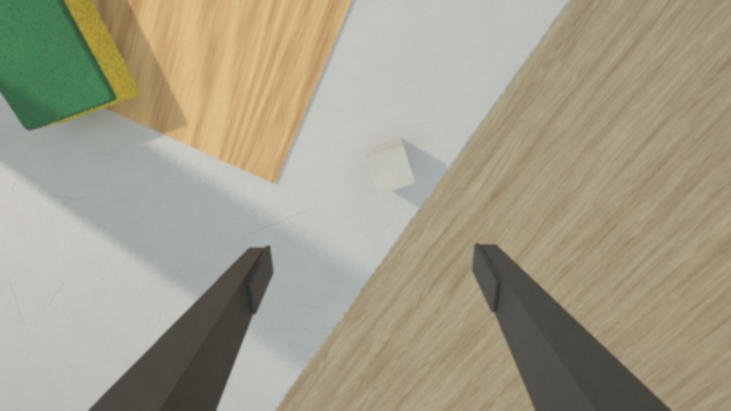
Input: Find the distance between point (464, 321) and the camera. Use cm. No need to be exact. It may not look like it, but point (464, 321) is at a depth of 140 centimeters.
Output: 140 centimeters
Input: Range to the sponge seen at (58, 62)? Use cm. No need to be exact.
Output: 28 centimeters
